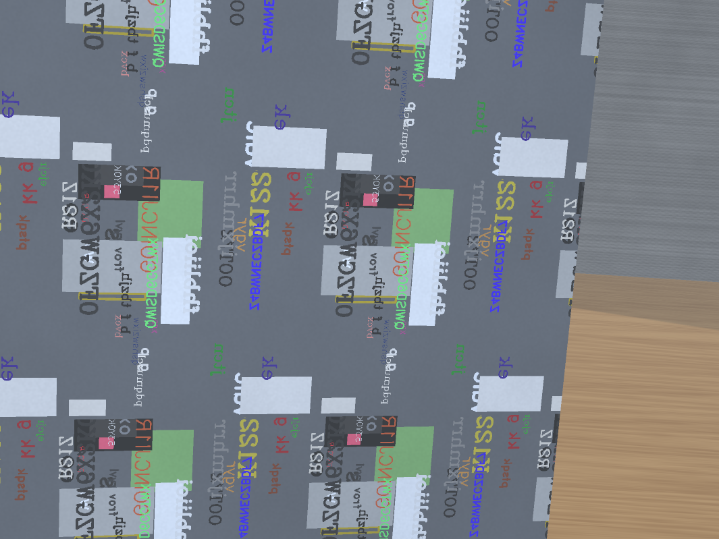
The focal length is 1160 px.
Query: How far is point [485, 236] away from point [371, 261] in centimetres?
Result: 3 cm.
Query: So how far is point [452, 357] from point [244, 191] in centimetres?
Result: 7 cm.
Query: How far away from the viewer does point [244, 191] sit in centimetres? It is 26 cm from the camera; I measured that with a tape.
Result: 26 cm.
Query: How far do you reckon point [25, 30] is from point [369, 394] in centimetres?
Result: 11 cm.
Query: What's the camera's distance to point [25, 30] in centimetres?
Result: 24 cm.
